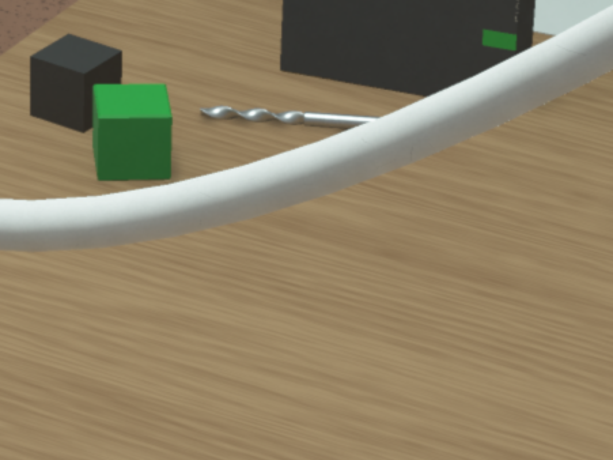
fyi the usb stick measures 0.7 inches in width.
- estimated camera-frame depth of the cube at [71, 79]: 51.6 inches
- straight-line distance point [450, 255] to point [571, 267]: 1.6 inches
